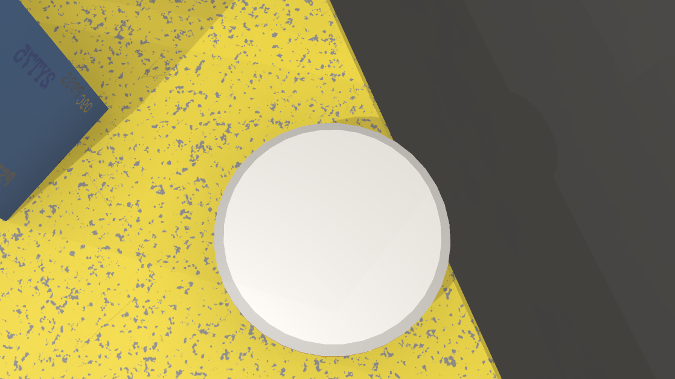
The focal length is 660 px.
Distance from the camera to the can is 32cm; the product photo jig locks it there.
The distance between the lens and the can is 32cm.
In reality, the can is 11.5cm wide.
